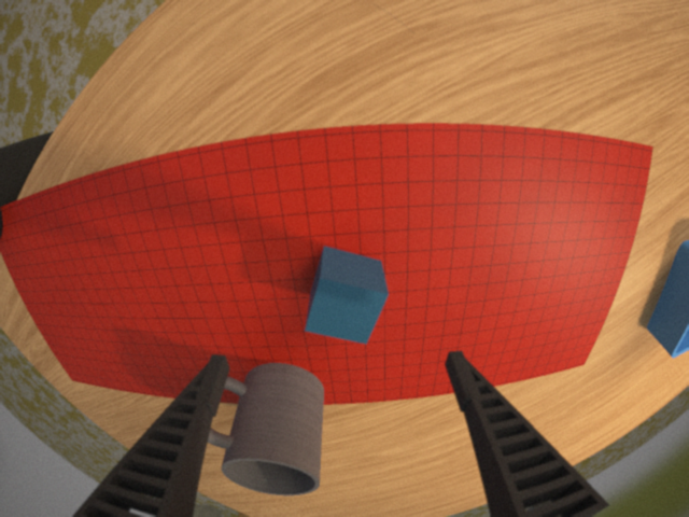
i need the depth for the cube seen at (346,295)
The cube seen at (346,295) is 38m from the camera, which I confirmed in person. 38m can't be right. It looks like about 0.156m.
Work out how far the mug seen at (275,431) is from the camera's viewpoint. Looks like 0.174m.
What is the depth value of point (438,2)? Estimated at 0.118m.
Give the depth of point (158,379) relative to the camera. That's 0.244m.
